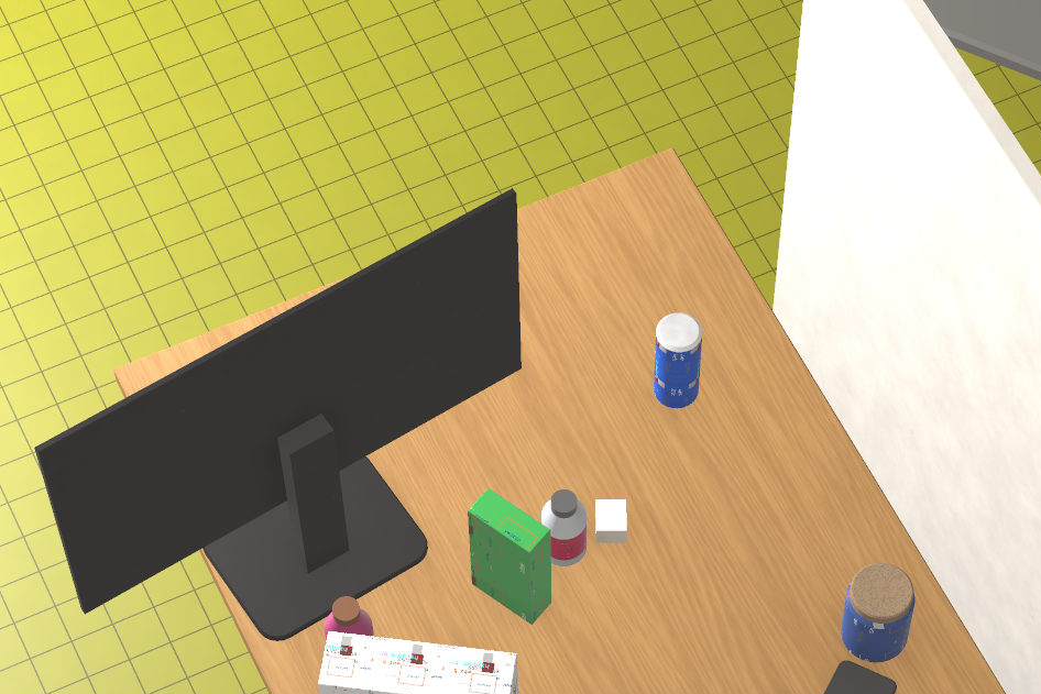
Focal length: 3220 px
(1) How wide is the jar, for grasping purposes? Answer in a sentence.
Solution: It measures about 0.08 m.
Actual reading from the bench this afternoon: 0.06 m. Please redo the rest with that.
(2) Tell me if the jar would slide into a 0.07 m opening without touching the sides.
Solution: Yep
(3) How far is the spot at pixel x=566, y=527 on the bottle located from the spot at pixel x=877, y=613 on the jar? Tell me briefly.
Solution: 0.29 m
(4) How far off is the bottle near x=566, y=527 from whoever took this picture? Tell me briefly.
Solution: Depth: 2.88 m.
